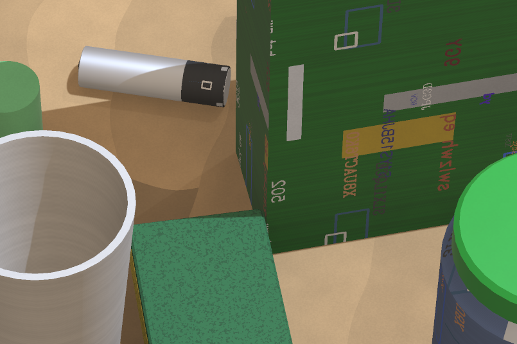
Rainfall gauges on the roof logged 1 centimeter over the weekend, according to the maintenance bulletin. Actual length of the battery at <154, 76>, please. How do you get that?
Depth: about 118.9 cm
Edges: (78, 65), (229, 87)
Apparent size = sqrt((229 - 78)^2 + (87 - 65)^2) = 153 px
Focal length: about 2730 px
Actual size = depth * apparent size / focal length = 118.9 * 153 / 2730 = 6.7 cm
